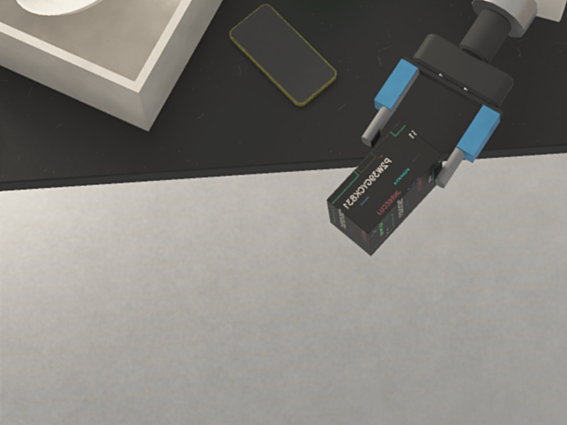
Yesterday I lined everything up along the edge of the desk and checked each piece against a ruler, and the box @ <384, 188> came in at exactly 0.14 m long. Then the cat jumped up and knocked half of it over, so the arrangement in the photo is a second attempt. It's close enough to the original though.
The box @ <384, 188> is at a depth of 2.44 m.
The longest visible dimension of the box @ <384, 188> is 0.14 m.
